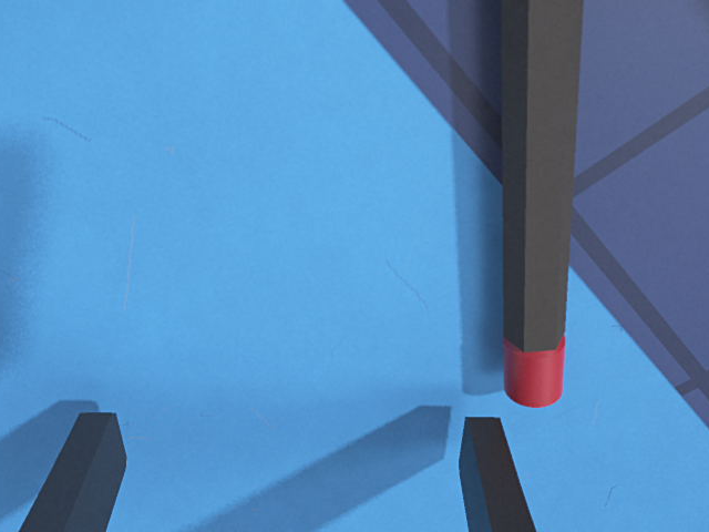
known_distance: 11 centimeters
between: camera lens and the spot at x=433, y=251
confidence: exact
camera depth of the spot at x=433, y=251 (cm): 11
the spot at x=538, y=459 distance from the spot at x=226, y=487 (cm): 6.4
